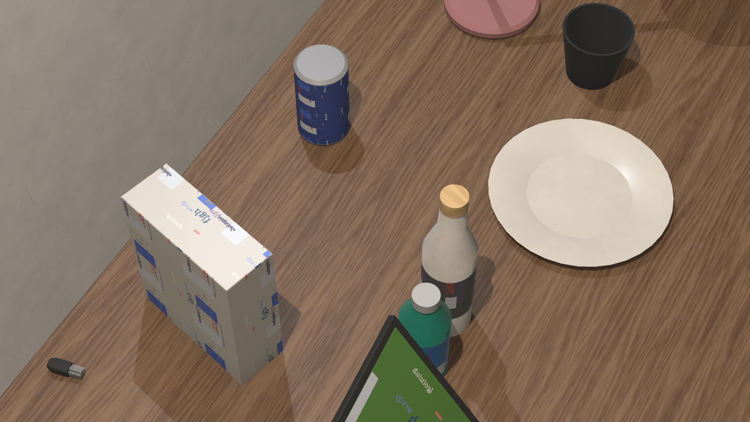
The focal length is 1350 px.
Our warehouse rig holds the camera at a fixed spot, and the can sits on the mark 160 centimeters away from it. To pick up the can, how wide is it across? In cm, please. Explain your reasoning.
Depth ≈ 160.0 cm (as stated)
Edge pixels: (295, 95), (348, 94)
Size in the image = √((348 - 295)² + (95 - 94)²) = 53 px
Physical size = depth · size in the image / focal length = 160.0 · 53 / 1350 = 6.3 cm
